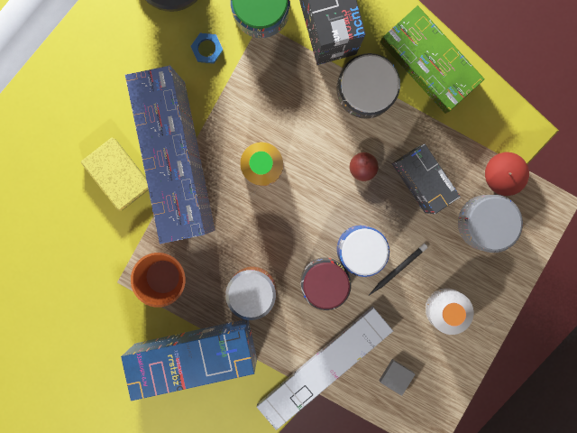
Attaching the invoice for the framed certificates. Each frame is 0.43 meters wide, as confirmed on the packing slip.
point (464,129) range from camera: 2.39 meters
